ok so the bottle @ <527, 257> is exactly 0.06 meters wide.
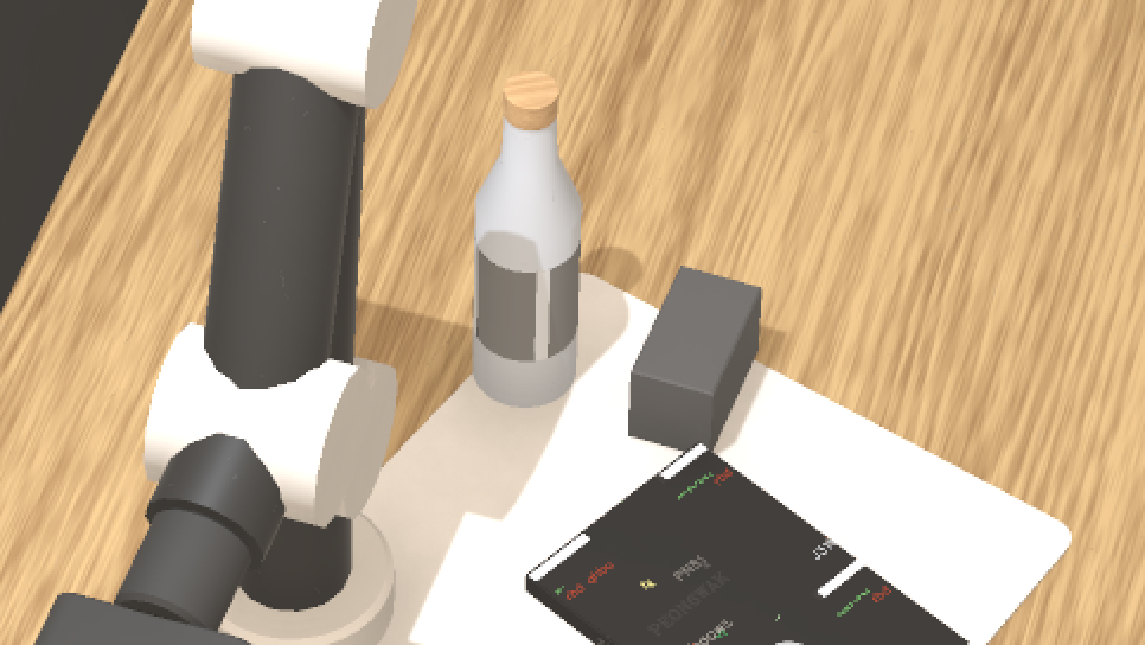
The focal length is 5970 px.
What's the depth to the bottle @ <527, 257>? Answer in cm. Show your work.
Actual size = 6.0 cm (your figure)
Opposite edges: (474, 238), (579, 240)
Apparent size = sqrt((579 - 474)^2 + (240 - 238)^2) = 105 px
Distance = focal length * actual size / apparent size = 5970 * 6.0 / 105 = 341.1 cm
